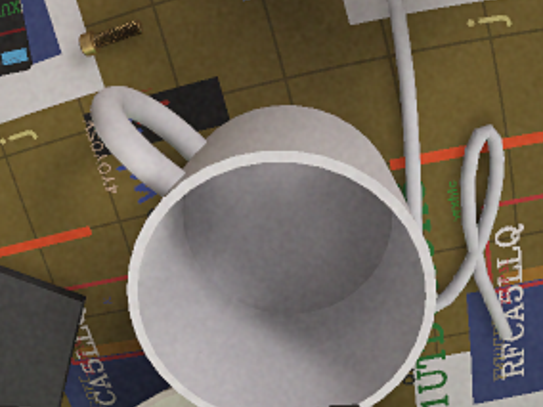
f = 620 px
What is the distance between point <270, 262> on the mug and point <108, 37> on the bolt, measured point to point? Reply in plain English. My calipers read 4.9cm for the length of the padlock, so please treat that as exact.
The Euclidean distance from point <270, 262> on the mug to point <108, 37> on the bolt measures 10.8cm.
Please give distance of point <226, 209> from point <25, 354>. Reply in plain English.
The distance from point <226, 209> to point <25, 354> is 12cm.
